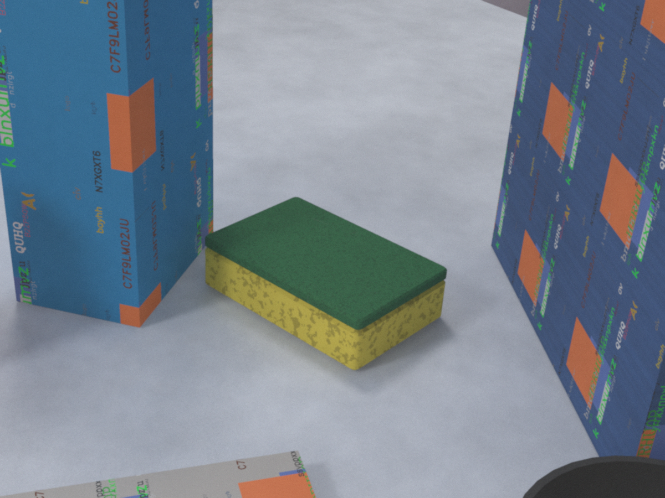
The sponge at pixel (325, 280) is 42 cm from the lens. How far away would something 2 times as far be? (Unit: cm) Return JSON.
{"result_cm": 84}

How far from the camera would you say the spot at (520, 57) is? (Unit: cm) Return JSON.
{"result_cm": 77}

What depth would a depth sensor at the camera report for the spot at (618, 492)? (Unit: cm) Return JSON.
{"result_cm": 32.8}

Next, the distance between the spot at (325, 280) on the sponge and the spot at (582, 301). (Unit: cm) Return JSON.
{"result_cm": 10.6}

